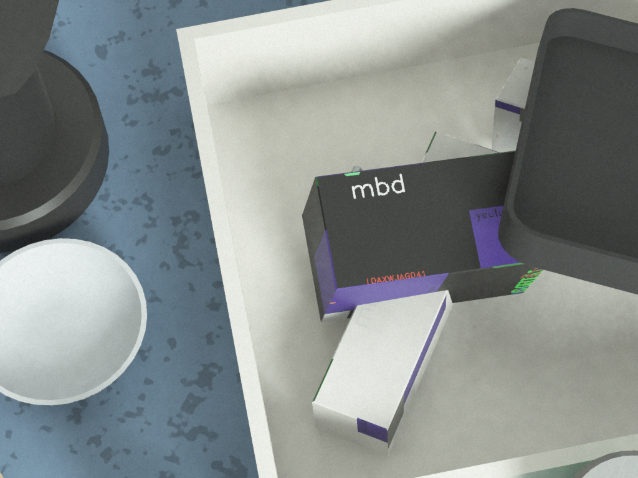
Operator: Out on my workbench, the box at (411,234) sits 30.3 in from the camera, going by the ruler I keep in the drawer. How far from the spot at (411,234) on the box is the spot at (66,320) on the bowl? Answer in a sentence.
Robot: I get 7.1 in.
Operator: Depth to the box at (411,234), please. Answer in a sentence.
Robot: The camera is 30.3 in from the box at (411,234).
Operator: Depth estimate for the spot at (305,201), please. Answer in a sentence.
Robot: The depth is 33.8 in.
